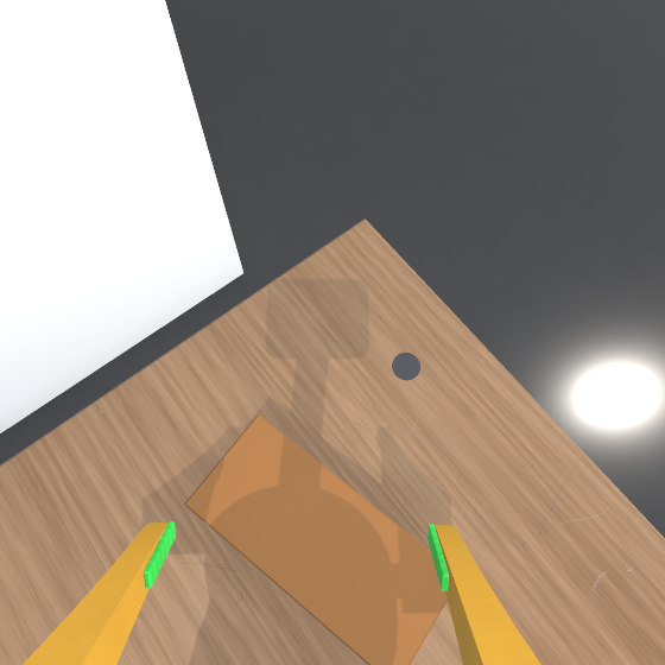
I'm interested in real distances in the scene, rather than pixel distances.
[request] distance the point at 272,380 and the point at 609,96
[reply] 149.4 centimetres.
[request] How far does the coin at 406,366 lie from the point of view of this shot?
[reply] 34.8 centimetres.
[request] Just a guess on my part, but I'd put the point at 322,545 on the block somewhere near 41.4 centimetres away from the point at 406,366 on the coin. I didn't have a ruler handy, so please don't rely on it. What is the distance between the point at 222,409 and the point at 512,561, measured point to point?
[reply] 22.4 centimetres.
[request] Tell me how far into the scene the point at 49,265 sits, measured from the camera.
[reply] 67.2 centimetres.
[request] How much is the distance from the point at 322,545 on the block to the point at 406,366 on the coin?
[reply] 15.8 centimetres.
